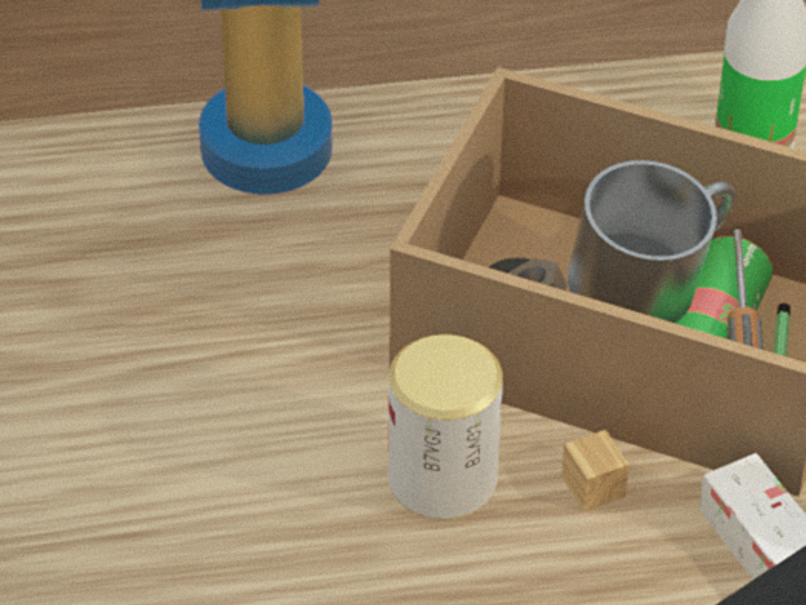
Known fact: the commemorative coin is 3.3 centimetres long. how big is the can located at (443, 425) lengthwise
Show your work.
Distance ≈ 176.1 cm
Edge pixels: (443, 518), (446, 336)
Apparent span = √((446 − 443)² + (518 − 336)²) = 182 px
Focal length ≈ 2660 px
Physical span = distance × apparent span ÷ focal length = 176.1 × 182 ÷ 2660 = 12.0 cm
